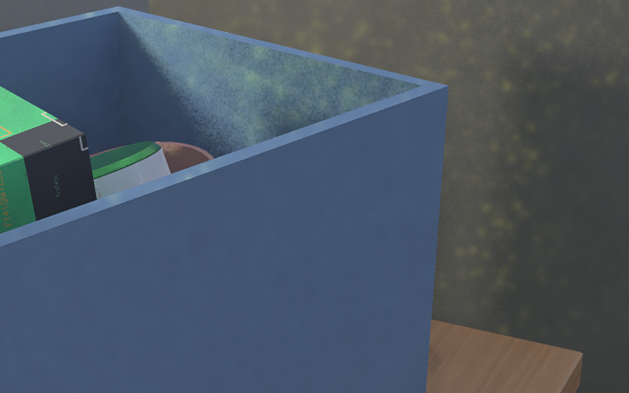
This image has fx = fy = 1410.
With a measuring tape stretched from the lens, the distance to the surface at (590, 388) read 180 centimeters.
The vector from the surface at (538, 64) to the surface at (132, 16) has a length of 56.4 centimeters.
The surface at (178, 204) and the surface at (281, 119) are 34.6 centimeters apart.
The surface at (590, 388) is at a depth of 180 centimeters.
